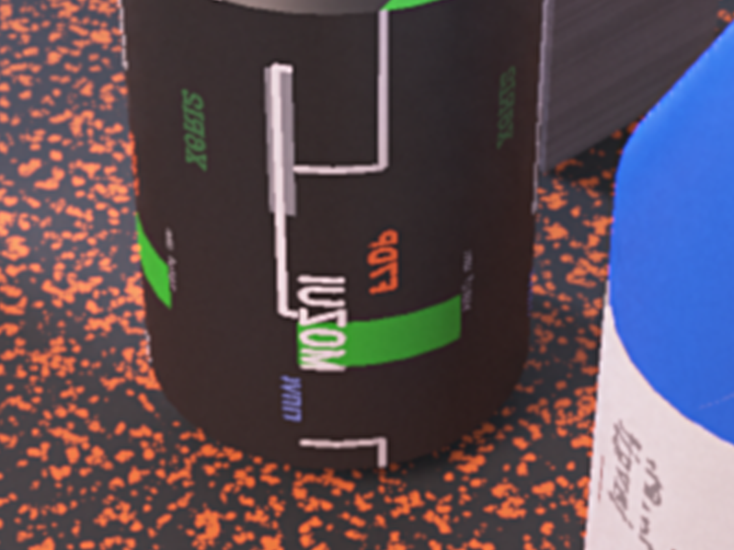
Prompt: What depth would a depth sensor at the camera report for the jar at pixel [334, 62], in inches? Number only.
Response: 12.9

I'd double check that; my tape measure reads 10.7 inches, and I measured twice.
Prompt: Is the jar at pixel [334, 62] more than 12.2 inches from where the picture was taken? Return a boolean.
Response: false

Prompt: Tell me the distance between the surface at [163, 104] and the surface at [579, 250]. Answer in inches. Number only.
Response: 3.6

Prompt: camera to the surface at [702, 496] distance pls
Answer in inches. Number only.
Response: 8.9

